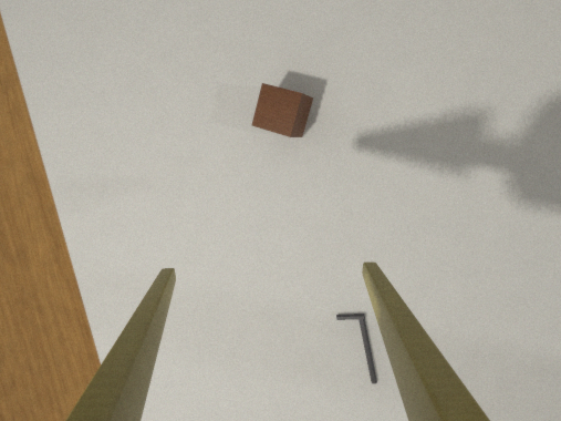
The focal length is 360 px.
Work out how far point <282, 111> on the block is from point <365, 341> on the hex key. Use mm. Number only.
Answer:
213
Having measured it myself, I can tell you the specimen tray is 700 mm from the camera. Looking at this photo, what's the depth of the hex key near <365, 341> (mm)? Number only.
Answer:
325
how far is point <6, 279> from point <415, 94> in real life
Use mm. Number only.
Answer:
1875
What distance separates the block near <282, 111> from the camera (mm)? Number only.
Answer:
280
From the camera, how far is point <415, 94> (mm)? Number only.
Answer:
279
